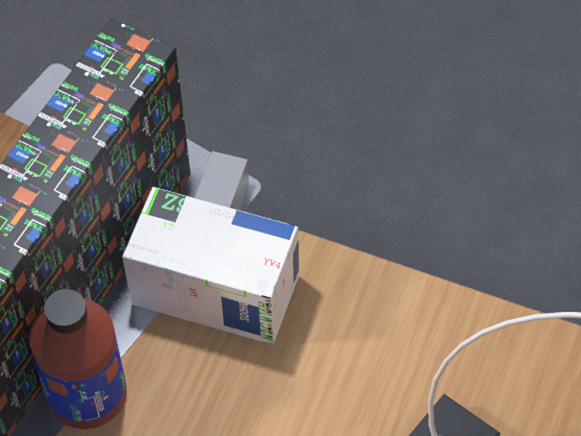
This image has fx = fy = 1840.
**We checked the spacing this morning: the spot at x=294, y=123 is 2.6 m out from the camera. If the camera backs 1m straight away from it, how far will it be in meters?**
3.6m

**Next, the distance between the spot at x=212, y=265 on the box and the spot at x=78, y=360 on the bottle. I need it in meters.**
approximately 0.14m

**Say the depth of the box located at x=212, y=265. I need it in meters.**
approximately 1.43m

